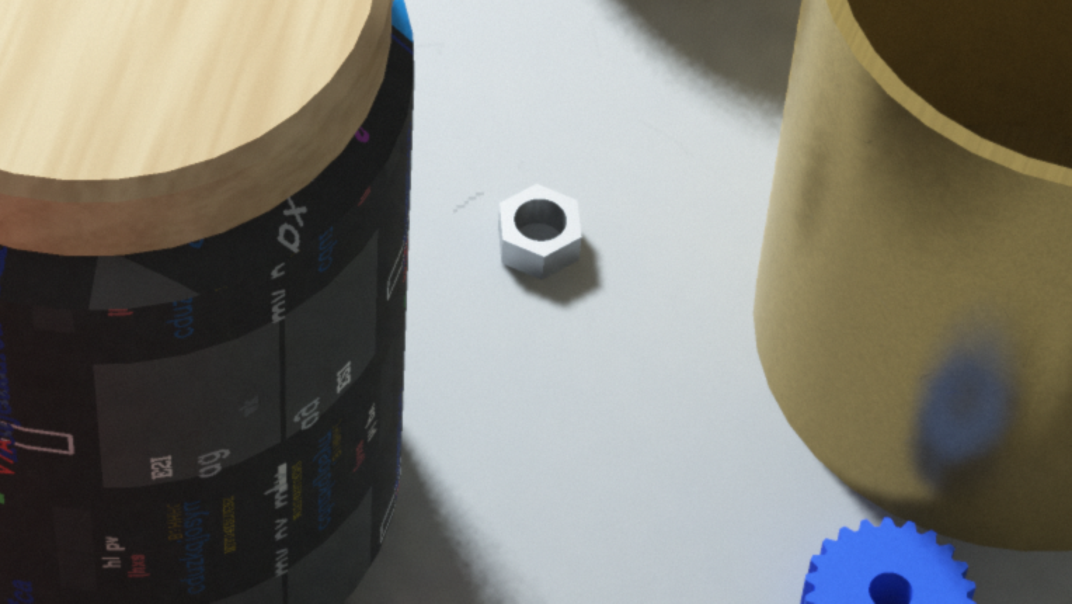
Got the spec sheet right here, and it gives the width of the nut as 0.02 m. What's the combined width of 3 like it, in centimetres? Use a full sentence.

That comes to 6 cm.

